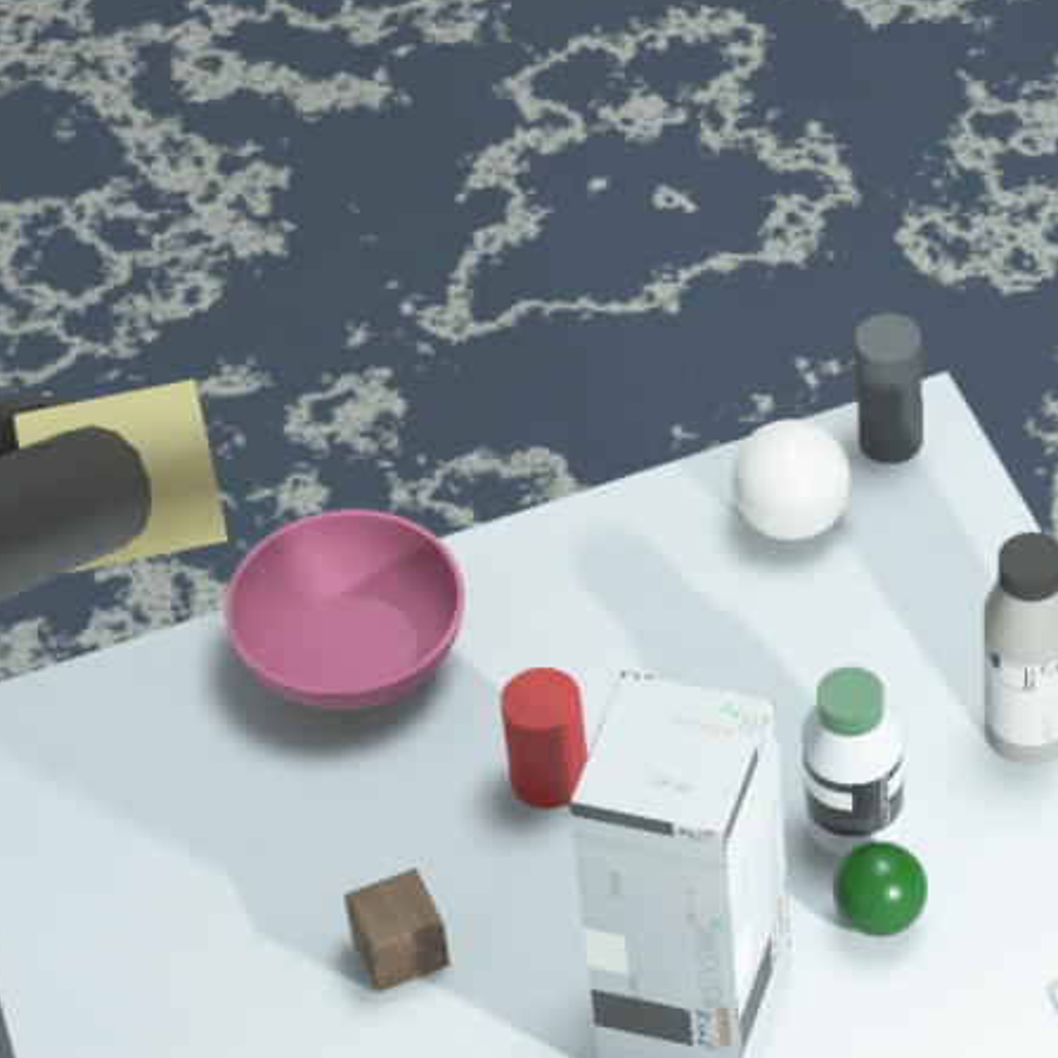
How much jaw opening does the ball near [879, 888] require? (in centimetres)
4 cm.
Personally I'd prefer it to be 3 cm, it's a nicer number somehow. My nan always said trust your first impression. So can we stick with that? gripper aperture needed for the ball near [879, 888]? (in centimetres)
4 cm.
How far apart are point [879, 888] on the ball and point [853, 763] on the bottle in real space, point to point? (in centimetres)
6 cm.
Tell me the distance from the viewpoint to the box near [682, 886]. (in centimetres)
208 cm.
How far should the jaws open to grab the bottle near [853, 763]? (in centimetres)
4 cm.
